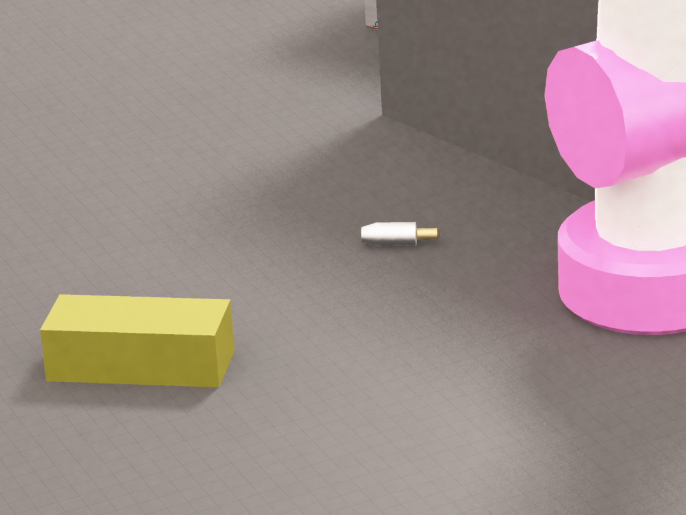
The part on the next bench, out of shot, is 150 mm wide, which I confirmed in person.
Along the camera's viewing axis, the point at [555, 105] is 1191 mm out.
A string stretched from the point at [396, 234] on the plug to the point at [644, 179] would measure 150 mm.
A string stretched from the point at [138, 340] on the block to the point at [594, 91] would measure 224 mm.
